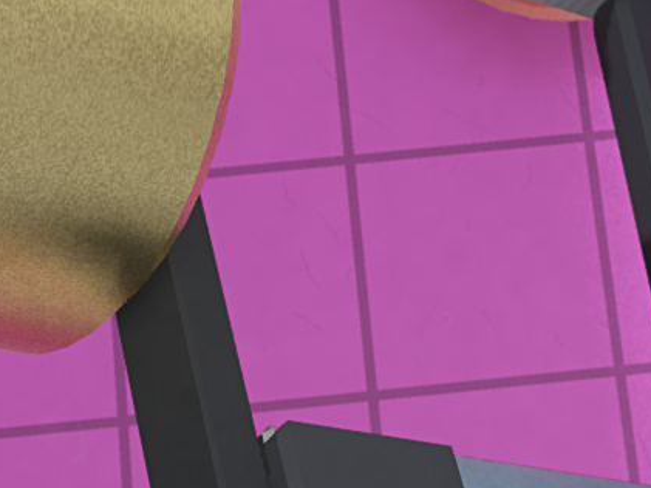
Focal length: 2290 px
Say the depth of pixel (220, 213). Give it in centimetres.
Around 55.7 centimeters.
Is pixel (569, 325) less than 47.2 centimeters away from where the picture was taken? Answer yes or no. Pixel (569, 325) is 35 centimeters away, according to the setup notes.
Yes.
